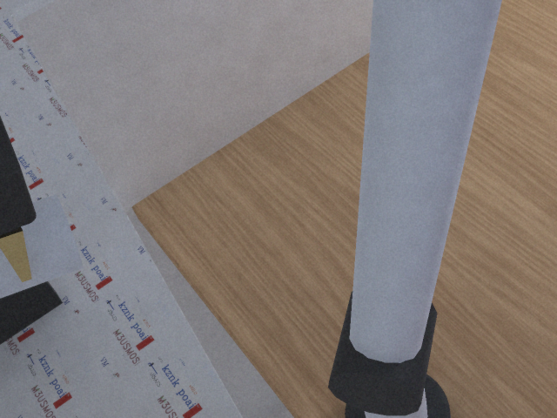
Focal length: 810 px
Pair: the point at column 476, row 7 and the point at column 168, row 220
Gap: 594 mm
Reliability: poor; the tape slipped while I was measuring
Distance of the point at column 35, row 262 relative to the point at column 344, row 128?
521 mm
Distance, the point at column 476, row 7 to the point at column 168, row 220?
731 mm
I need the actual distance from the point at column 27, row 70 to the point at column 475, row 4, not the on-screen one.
2341 mm
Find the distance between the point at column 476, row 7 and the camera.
354 mm
